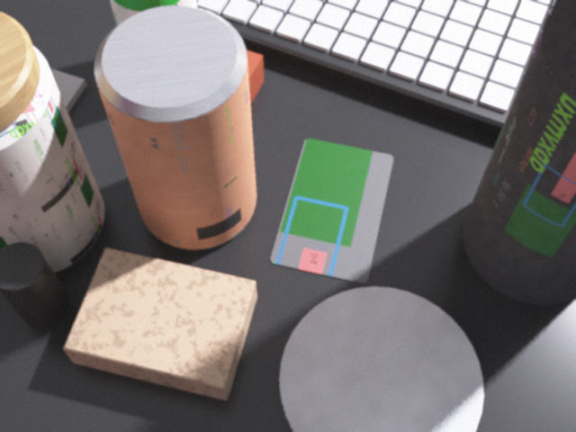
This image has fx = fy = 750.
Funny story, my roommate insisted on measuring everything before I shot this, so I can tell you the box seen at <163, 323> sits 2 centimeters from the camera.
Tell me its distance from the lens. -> Roughly 36.6 centimeters. The 2 centimeters figure must have the wrong number or unit.
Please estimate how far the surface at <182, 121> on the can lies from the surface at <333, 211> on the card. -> 13.8 centimeters
